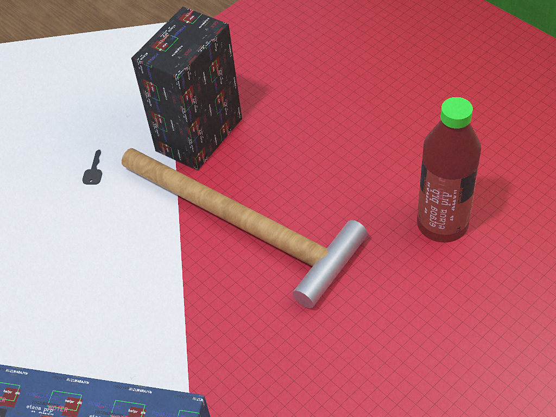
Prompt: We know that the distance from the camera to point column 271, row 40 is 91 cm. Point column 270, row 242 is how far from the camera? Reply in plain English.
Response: The camera is 74.7 cm from point column 270, row 242.

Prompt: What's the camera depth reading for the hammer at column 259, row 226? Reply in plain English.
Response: The depth is 74.7 cm.

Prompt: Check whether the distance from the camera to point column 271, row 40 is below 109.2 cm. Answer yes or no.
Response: yes

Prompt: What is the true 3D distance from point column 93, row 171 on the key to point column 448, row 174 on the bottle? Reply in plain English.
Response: I get 32.2 cm.

